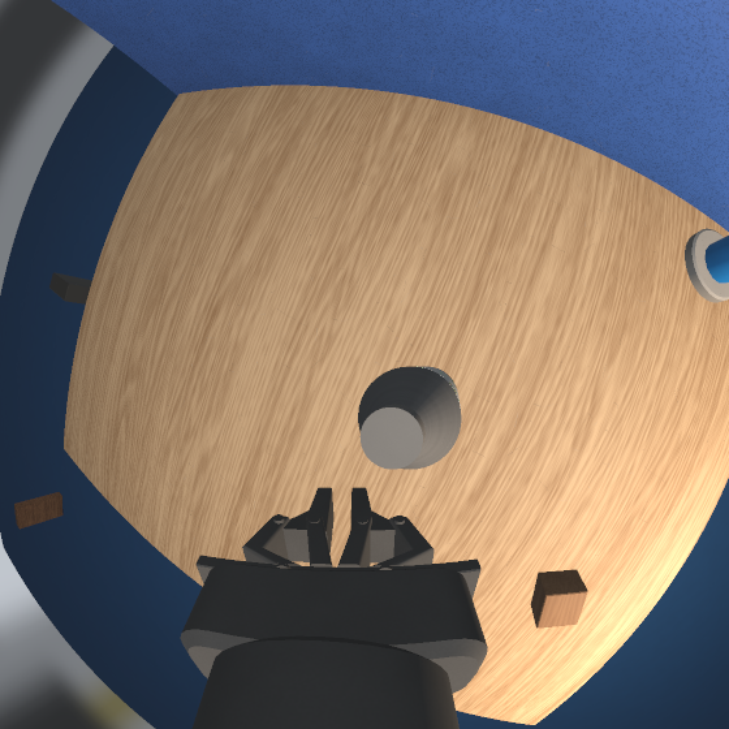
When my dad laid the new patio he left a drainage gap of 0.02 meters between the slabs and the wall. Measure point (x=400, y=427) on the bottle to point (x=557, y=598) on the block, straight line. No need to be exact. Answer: 0.31 meters.
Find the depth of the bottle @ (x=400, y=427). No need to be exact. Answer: 0.16 meters.
